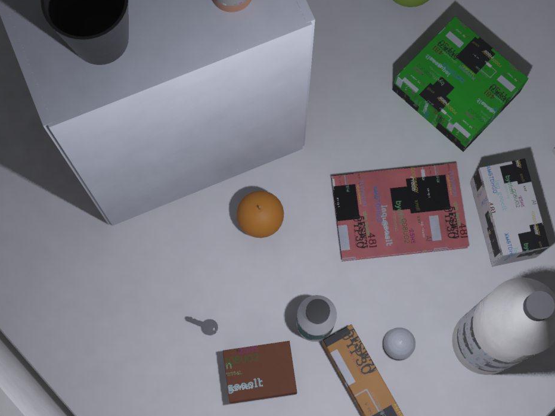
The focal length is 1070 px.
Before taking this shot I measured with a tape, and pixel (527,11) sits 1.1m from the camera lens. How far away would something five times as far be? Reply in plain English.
That would be 5.5m.
